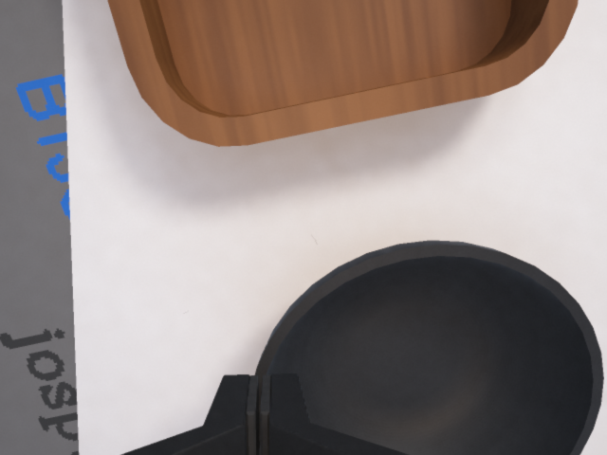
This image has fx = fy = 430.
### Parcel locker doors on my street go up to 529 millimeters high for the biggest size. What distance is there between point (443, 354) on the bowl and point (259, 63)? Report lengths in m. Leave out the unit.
0.11

